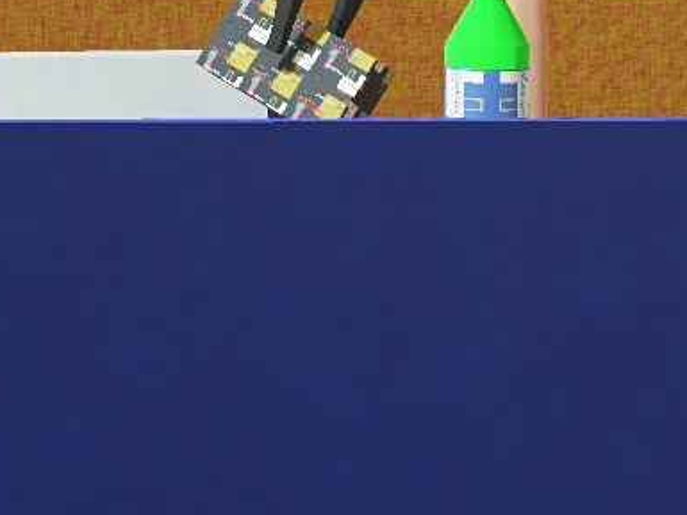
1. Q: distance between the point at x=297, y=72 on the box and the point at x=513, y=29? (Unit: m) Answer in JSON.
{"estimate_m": 0.44}
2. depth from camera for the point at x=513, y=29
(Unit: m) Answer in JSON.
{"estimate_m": 3.62}
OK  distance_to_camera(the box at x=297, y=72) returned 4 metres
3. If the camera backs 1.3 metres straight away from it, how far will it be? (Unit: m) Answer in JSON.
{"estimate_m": 5.3}
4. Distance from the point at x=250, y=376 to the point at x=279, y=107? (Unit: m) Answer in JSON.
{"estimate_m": 1.22}
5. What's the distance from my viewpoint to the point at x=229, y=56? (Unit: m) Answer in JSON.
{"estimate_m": 4.04}
